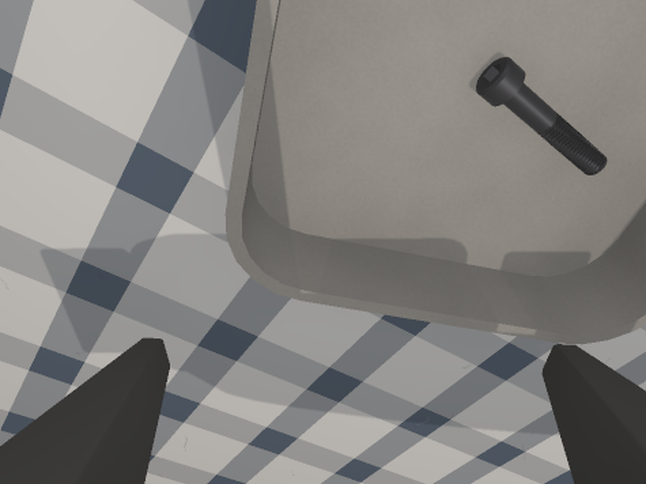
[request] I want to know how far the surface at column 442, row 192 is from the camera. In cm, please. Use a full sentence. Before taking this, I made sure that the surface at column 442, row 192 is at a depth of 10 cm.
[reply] The surface at column 442, row 192 is at a depth of 10 cm.
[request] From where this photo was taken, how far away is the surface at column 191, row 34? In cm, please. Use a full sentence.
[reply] The surface at column 191, row 34 sits 8.2 cm from the camera.
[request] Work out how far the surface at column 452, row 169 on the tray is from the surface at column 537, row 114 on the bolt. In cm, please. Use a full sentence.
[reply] Going straight from the surface at column 452, row 169 on the tray to the surface at column 537, row 114 on the bolt covers 1.9 cm.
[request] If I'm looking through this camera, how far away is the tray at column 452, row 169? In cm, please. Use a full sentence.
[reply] The camera is separated from the tray at column 452, row 169 by 9.7 cm.
